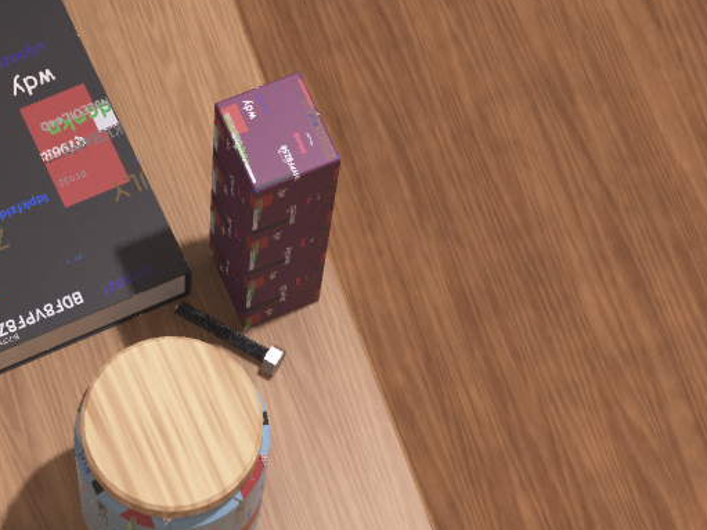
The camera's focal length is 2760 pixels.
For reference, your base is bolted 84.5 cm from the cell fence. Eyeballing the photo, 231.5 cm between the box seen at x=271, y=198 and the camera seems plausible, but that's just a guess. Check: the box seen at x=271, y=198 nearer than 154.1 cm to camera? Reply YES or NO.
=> YES
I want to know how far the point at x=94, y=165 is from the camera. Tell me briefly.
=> Seen from the camera, the point at x=94, y=165 lies at a depth of 131.8 cm.
